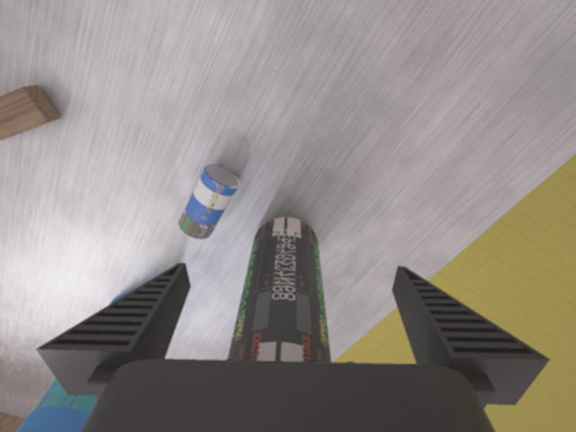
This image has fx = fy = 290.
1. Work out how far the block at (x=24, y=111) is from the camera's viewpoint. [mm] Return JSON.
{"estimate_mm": 180}
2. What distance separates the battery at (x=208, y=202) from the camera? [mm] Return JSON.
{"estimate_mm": 194}
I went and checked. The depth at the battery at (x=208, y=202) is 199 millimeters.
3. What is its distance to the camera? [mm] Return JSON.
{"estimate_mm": 199}
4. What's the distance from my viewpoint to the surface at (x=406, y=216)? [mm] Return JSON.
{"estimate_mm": 232}
